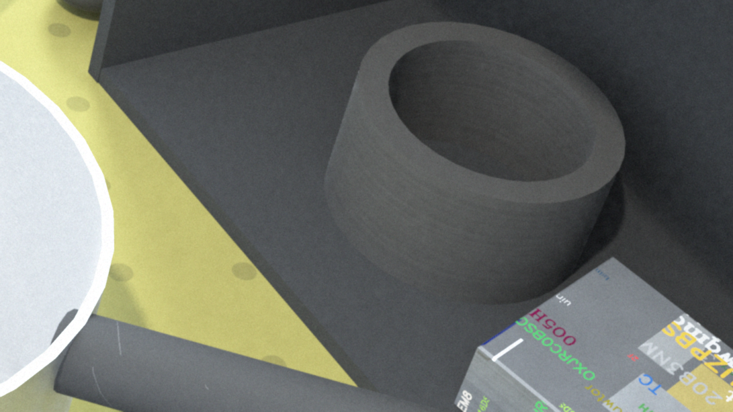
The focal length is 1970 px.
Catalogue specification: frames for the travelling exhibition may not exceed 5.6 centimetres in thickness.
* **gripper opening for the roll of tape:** 9.5 centimetres
